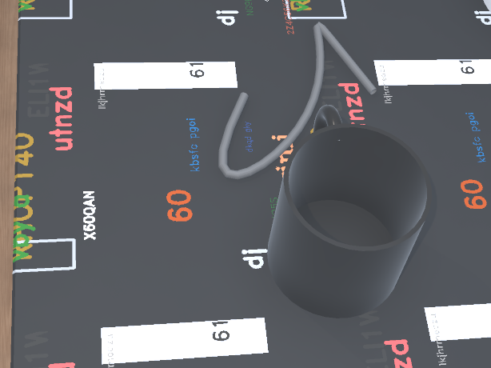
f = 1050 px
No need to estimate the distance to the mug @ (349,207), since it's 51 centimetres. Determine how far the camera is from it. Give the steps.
Depth ≈ 51.0 cm (your figure)
No estimate is needed, so the answer is 51.0 cm.
